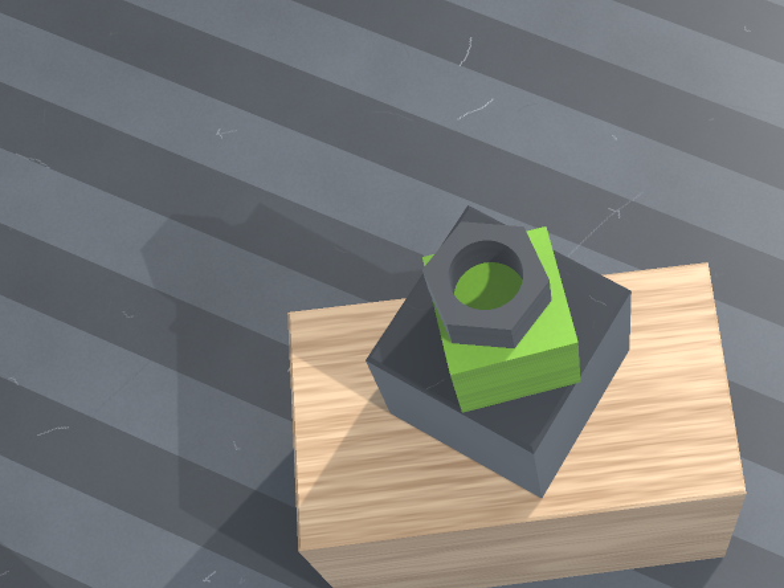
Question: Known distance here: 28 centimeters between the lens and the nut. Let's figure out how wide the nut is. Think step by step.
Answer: Depth = 28.0 cm (from the question)
Opposite edges: (437, 307), (539, 261)
Size in pixels = √((539 − 437)² + (307 − 261)²) = 112 px
Focal length ≈ 1510 px
Actual size = depth × size in pixels / focal length = 28.0 × 112 / 1510 = 2.1 cm
